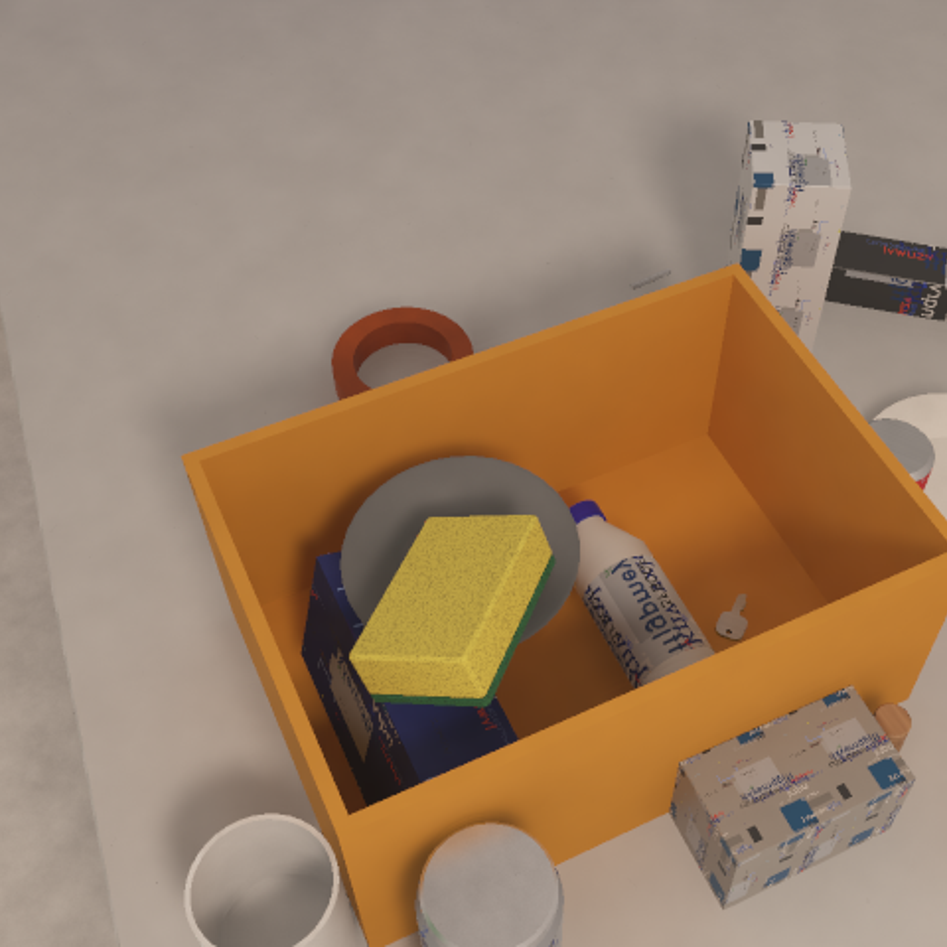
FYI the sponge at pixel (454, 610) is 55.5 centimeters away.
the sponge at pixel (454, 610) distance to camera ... 55.5 centimeters
